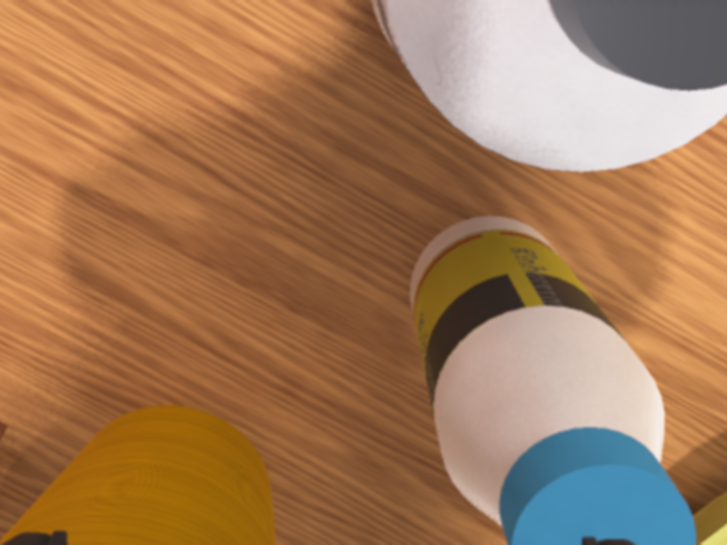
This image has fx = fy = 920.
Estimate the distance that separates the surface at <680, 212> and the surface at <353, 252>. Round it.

10 cm.

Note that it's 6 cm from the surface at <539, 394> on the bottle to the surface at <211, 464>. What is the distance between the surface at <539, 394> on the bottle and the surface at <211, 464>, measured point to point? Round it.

6 cm.

